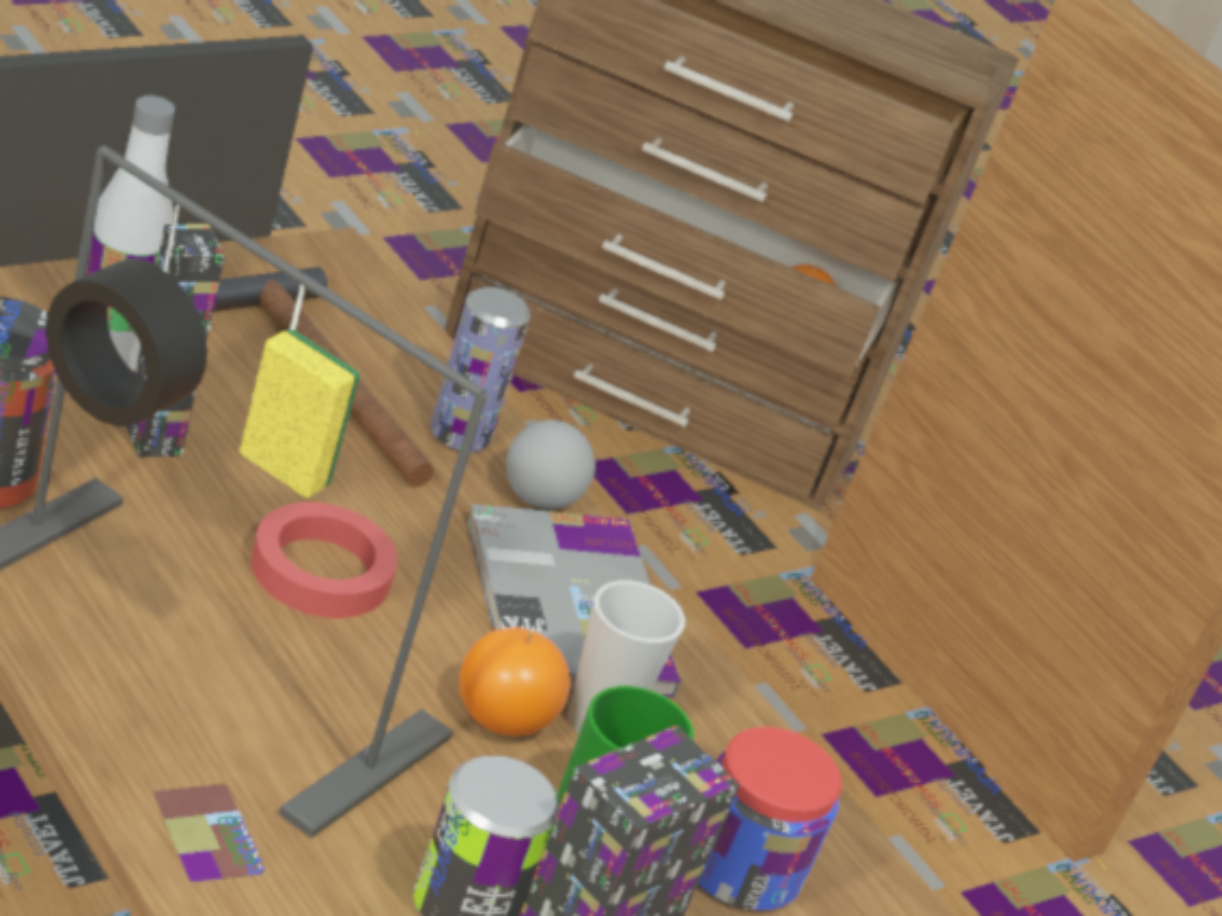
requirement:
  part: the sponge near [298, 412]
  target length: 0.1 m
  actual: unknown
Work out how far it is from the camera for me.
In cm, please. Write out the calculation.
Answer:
Physical size ≈ 9.6 cm
Edge pixels: (280, 479), (317, 345)
Size in the image = √((317 − 280)² + (479 − 345)²) = 139 px
Focal length ≈ 2620 px
Depth = focal length × physical size ÷ size in the image = 2620 × 9.6 ÷ 139 = 180.9 cm
